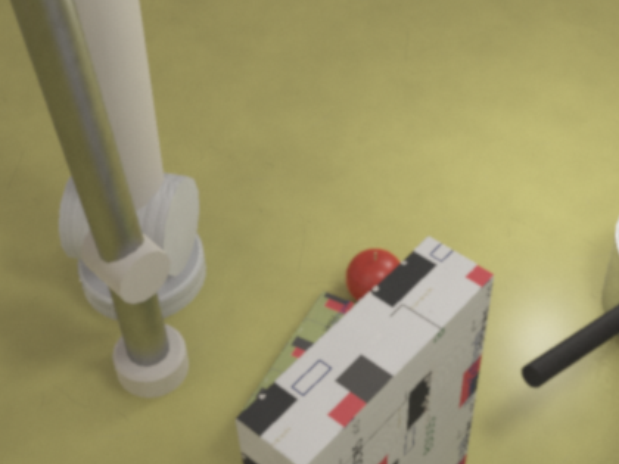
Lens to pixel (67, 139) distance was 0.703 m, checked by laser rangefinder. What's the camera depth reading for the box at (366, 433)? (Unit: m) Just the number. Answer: 0.613
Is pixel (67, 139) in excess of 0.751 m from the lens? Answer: No
